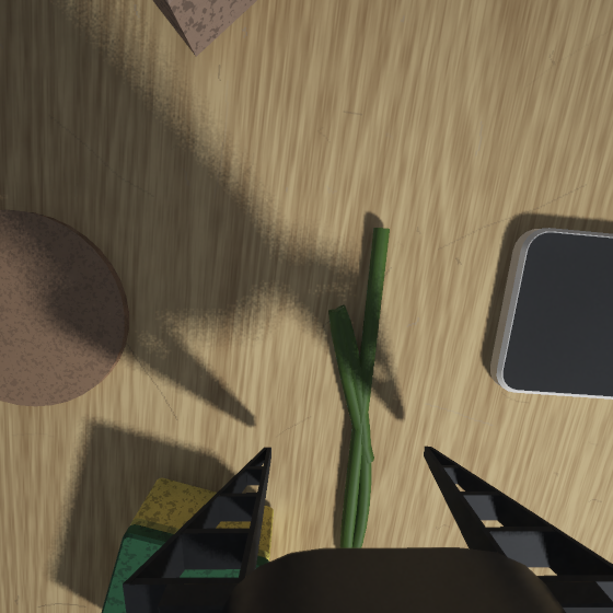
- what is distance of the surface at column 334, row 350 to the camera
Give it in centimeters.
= 15
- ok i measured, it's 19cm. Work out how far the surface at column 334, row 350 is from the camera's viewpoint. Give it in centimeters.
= 19
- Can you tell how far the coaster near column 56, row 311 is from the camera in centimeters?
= 18
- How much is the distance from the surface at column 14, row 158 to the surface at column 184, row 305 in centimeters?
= 11
